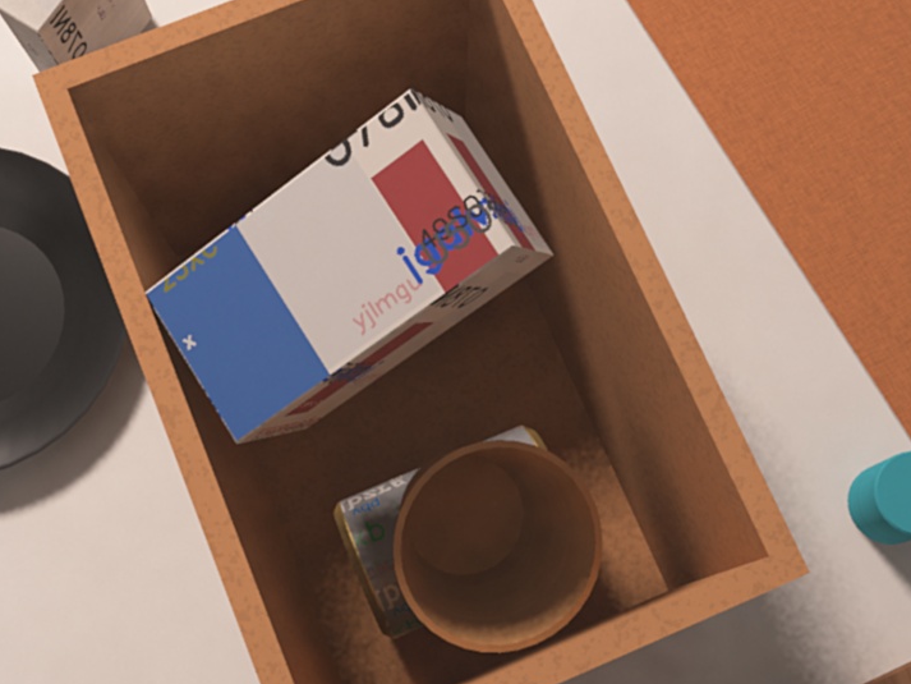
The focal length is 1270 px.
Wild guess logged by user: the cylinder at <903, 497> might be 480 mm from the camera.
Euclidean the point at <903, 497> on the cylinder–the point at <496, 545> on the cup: 213 mm.
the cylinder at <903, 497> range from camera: 647 mm.
